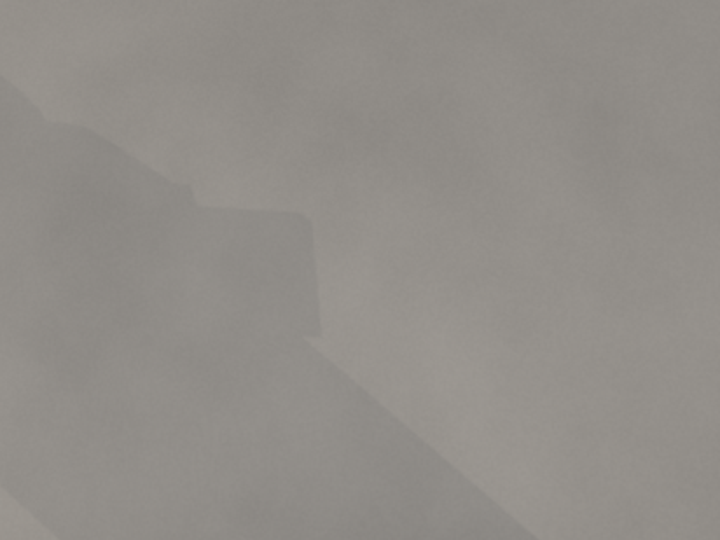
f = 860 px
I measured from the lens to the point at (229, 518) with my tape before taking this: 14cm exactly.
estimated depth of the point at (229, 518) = 14cm
